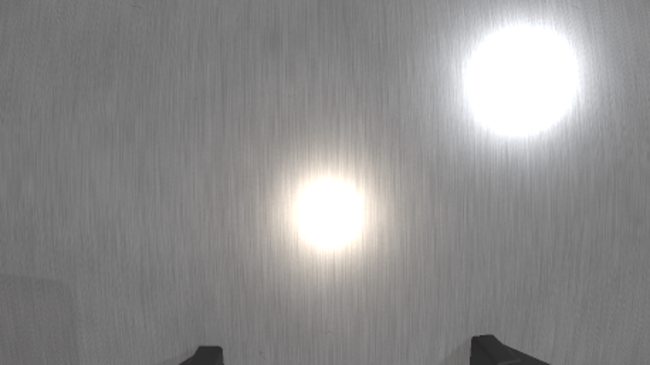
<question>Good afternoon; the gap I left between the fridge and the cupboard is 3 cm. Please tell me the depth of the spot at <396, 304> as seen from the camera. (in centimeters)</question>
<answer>~13.6 cm</answer>
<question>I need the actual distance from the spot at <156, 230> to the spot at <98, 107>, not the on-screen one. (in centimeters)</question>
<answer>~4.6 cm</answer>
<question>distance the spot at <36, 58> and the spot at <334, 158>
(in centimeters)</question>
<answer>~11.3 cm</answer>
